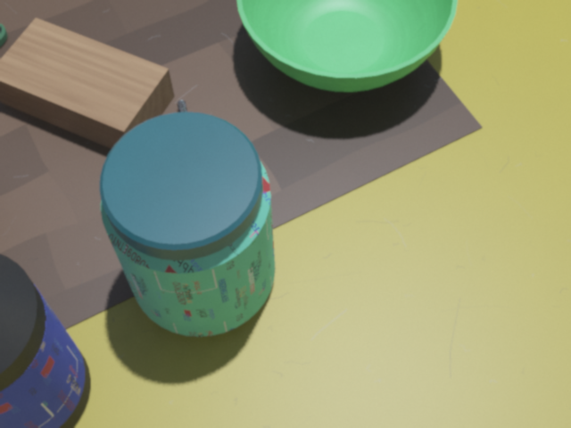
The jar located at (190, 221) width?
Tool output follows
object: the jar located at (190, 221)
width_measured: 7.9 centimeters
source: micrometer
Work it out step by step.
Real size ≈ 7.9 cm (your figure)
There's nothing to calculate: the width is 7.9 cm.
